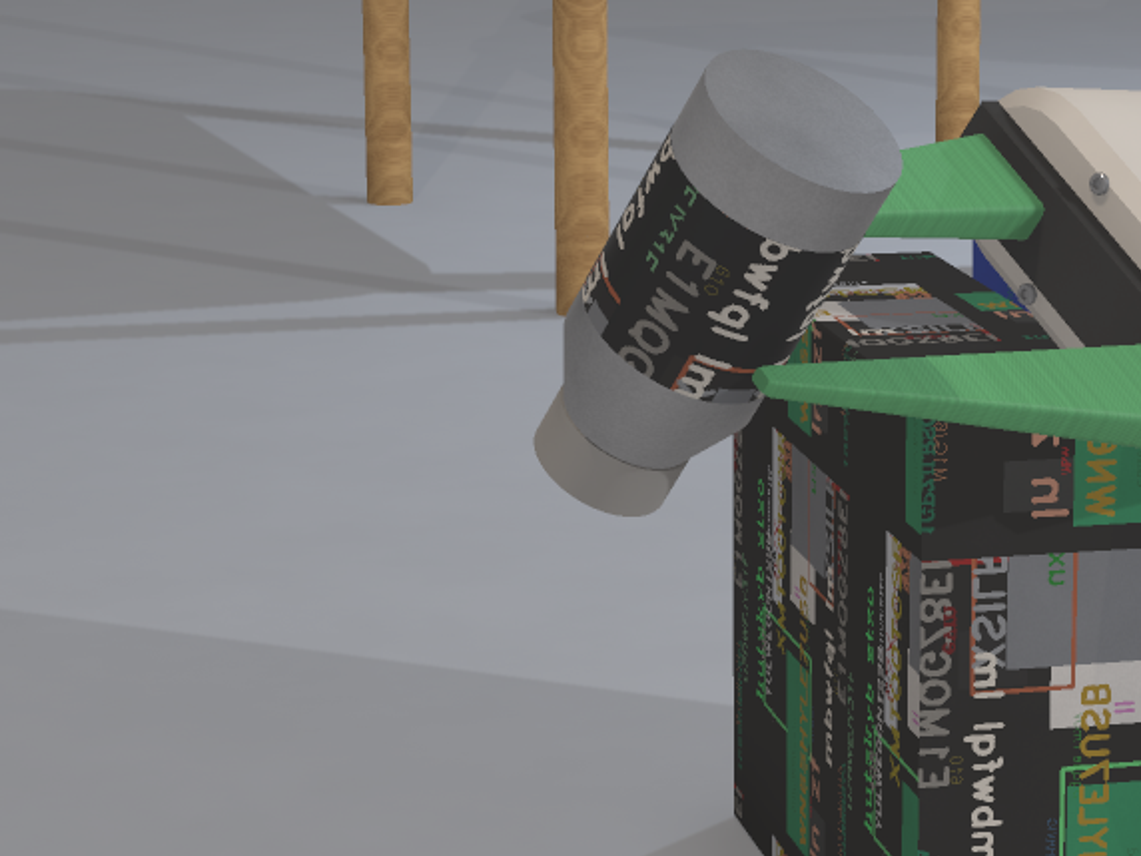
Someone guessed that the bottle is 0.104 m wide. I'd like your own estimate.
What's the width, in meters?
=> 0.042
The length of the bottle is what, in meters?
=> 0.099
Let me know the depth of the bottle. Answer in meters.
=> 0.705
